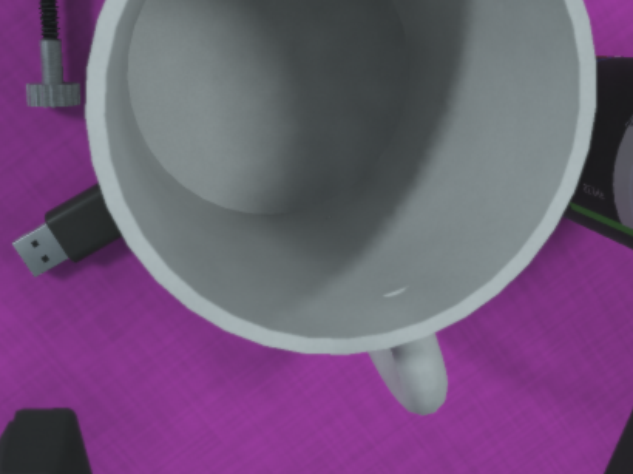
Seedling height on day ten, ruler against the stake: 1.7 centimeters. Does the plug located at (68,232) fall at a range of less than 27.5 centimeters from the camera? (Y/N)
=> Y
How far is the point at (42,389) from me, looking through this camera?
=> 24 centimeters
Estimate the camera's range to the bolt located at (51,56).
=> 20.6 centimeters
